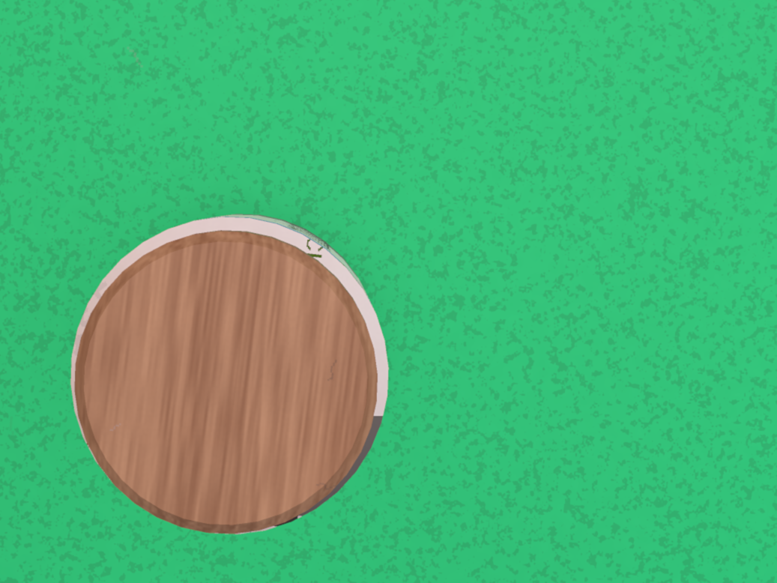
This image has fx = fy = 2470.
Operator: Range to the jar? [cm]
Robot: Approx. 47cm.
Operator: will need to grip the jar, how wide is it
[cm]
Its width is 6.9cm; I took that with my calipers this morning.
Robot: 6.9cm.
